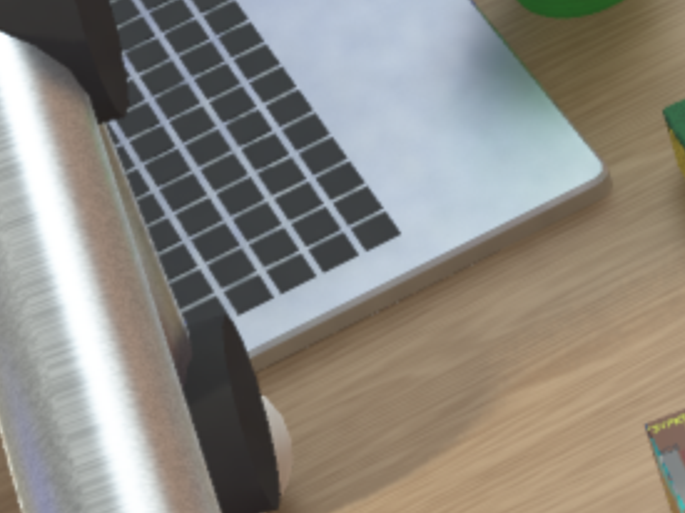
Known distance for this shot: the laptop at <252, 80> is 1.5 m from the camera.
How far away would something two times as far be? It works out to 3 m.
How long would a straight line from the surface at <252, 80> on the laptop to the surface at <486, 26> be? It comes to 0.1 m.
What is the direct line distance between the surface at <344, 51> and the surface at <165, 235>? It comes to 0.12 m.
